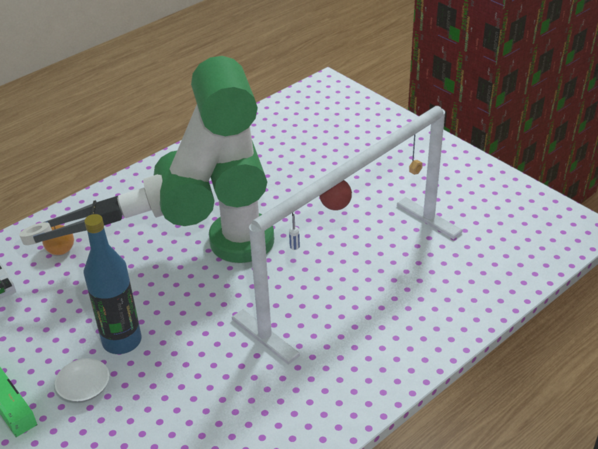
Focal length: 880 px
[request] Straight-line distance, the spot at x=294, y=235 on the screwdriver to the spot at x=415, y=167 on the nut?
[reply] 1.1 ft
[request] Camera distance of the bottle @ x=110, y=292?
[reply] 5.1 ft
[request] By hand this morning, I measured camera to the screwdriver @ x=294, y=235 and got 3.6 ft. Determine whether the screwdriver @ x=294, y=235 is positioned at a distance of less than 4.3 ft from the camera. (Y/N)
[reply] Y
